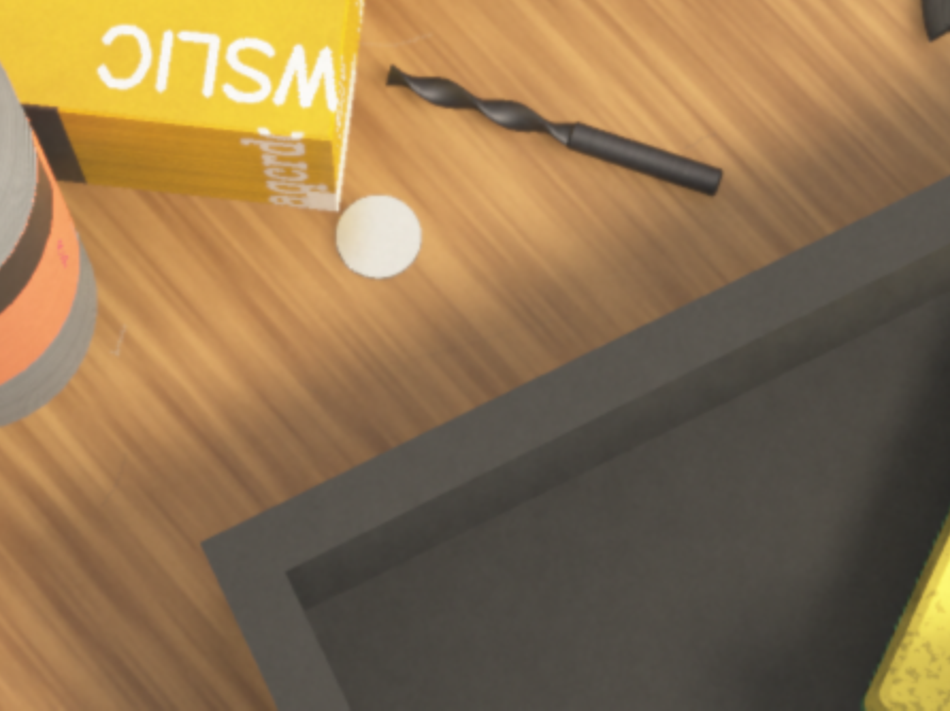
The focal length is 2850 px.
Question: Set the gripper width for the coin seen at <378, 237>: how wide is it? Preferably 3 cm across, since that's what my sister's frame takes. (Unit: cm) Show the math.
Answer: Depth ≈ 67.9 cm
Edges: (337, 238), (420, 238)
Span in pixels = 420 − 337 = 83 px
Real span = depth × span in pixels / focal length = 67.9 × 83 / 2850 = 2.0 cm
